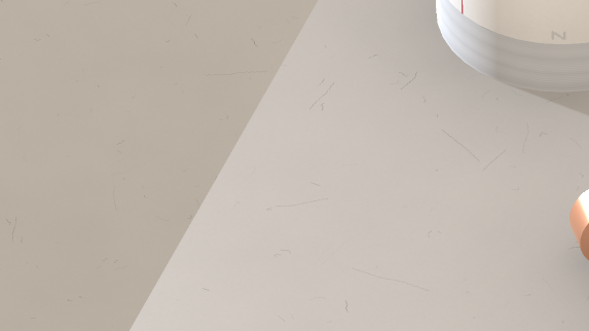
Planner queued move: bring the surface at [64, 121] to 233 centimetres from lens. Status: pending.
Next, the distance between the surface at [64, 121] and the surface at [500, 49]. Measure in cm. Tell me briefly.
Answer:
Straight line: 27 centimetres.
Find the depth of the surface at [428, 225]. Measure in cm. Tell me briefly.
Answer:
87 centimetres or so.
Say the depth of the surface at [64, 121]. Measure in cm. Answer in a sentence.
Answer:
It's 114 centimetres away.
